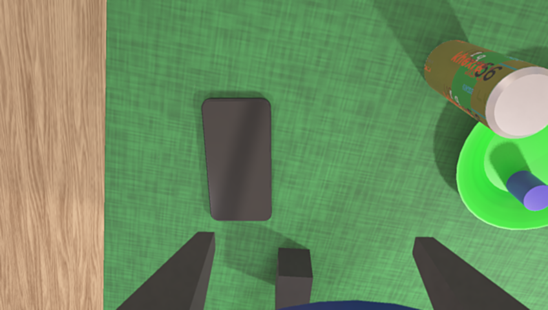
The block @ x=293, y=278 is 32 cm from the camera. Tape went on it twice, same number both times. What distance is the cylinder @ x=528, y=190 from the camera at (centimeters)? 29.4 cm
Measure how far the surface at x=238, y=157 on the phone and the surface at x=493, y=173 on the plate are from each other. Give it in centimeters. 21.1 cm
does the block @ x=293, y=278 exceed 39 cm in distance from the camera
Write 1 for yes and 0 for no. 0
